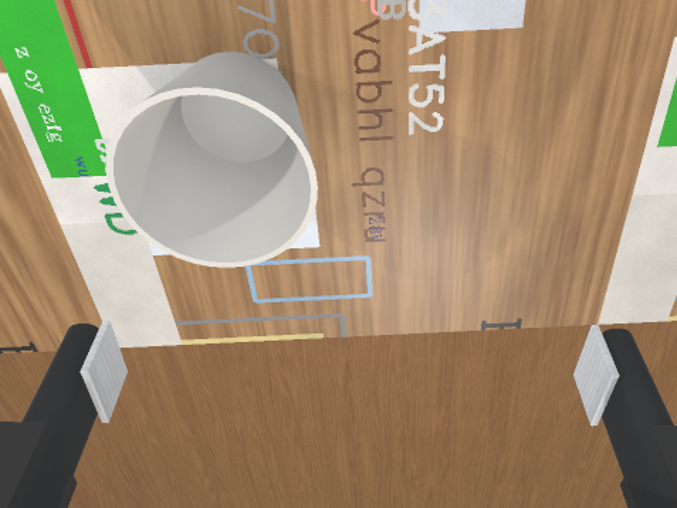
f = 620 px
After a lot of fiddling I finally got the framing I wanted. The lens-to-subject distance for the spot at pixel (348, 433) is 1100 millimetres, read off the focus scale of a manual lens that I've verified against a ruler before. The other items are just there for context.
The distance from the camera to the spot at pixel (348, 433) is 1100 millimetres.
